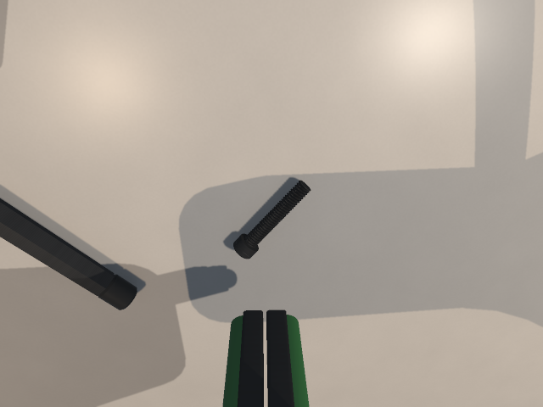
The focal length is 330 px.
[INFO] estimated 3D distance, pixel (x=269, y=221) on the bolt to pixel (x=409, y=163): 5.9 centimetres
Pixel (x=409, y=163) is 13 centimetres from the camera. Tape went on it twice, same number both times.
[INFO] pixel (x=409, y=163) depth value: 13 centimetres
